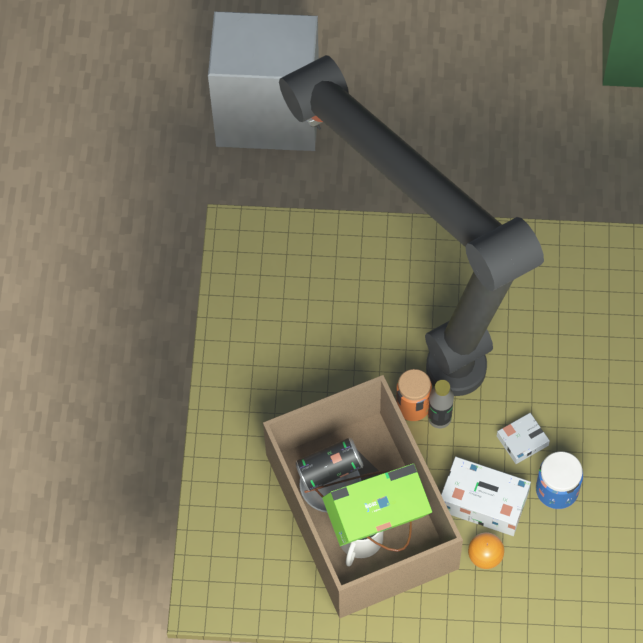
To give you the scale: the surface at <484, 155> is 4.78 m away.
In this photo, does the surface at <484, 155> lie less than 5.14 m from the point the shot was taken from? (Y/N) Y.
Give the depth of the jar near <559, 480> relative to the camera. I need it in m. 3.64
